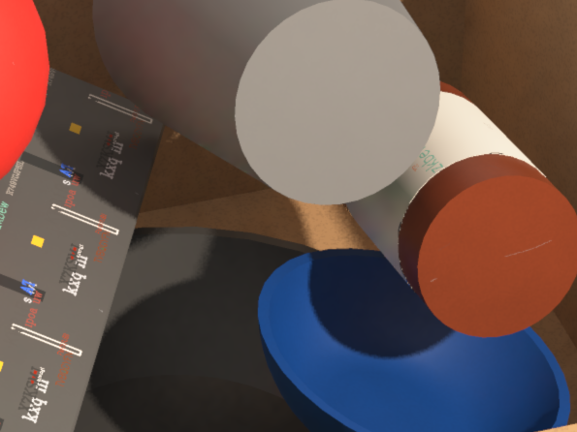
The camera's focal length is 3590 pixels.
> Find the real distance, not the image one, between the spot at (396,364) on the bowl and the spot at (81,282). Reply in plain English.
Around 93 millimeters, point to point.
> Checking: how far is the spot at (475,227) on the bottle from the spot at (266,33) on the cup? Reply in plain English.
Close to 75 millimeters.
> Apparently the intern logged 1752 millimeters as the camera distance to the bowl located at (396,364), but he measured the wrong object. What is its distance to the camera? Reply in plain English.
Roughly 962 millimeters.
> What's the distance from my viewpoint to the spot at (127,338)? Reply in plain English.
Somewhere near 995 millimeters.
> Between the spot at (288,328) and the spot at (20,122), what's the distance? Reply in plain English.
Roughly 93 millimeters.
